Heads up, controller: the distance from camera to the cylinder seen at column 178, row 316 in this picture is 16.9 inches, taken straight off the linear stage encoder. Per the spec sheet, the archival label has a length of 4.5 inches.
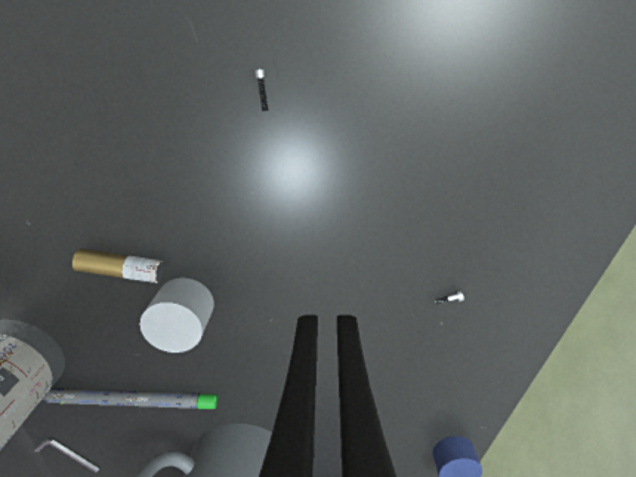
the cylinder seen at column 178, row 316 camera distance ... 16.9 inches
